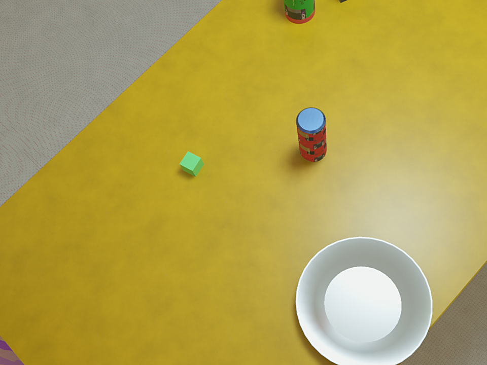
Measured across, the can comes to 51 millimeters.
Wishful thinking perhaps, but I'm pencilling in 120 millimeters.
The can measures 51 millimeters across.
